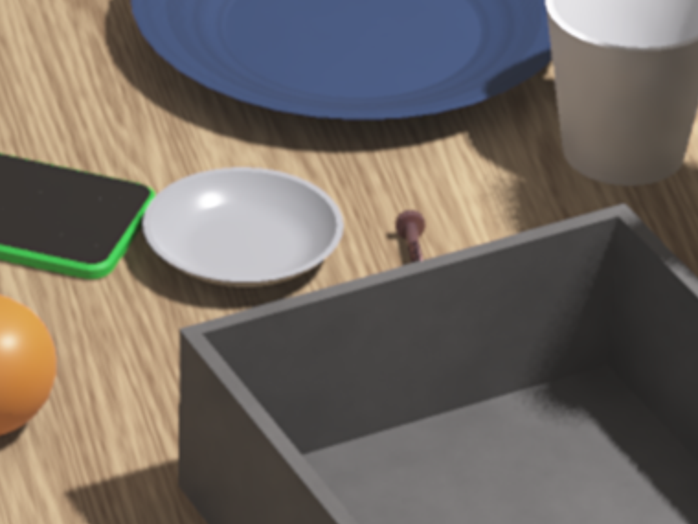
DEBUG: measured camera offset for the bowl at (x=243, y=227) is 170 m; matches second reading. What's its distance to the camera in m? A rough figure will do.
It looks closer to 2.1 m, so I'd double-check that 170 m.
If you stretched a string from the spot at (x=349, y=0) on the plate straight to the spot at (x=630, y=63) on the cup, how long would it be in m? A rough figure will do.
0.2 m
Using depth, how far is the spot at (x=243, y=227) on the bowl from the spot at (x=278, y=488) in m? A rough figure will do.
0.3 m
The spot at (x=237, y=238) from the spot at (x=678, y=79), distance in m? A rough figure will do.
0.2 m
